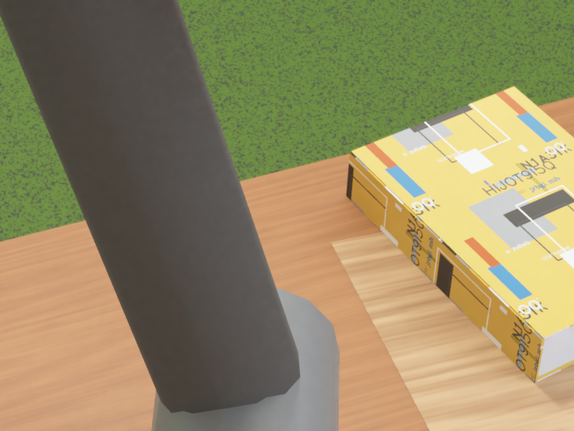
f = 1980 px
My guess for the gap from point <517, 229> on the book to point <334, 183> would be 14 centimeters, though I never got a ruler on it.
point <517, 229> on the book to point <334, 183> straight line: 13.1 centimeters
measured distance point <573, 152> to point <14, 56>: 174.3 centimeters
